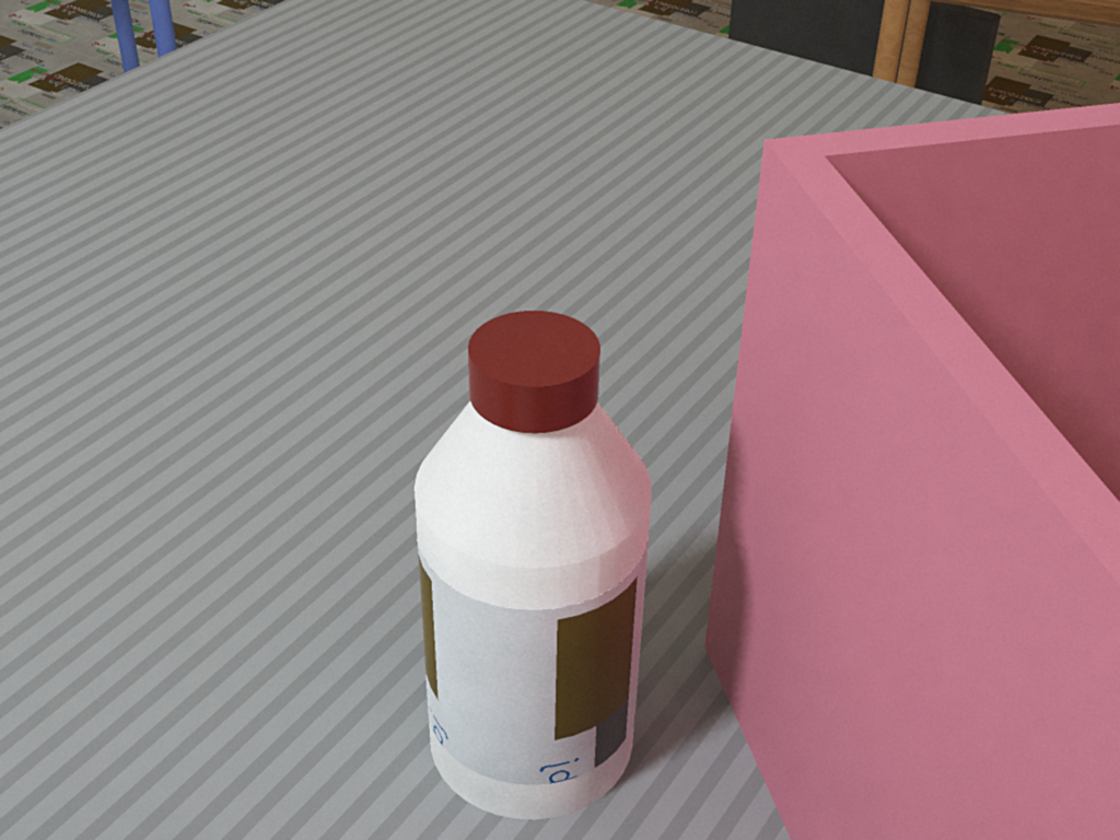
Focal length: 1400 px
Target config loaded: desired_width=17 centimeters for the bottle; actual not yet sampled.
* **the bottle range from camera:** 31.9 centimeters
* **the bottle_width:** 5.5 centimeters
